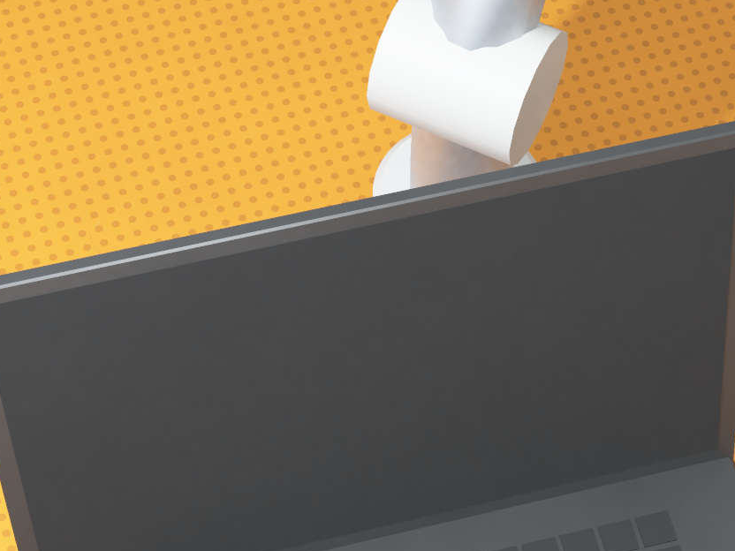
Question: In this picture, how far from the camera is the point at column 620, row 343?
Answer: About 1.078 m.

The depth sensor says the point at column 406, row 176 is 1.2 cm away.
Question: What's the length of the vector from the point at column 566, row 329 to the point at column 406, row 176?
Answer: About 0.182 m.

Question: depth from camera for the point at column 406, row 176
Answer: About 1.212 m, going by the photo. Is 1.2 cm a typo?

